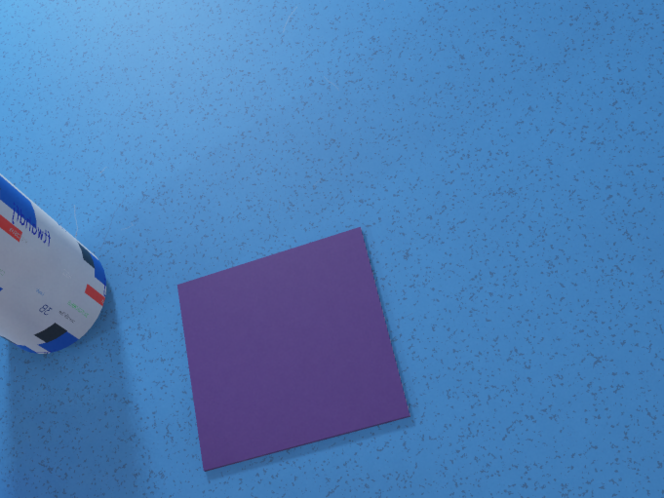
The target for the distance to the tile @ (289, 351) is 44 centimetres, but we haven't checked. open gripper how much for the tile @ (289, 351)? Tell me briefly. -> My estimate is 9.9 centimetres.
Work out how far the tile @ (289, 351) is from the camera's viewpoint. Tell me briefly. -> 40.3 centimetres or so.
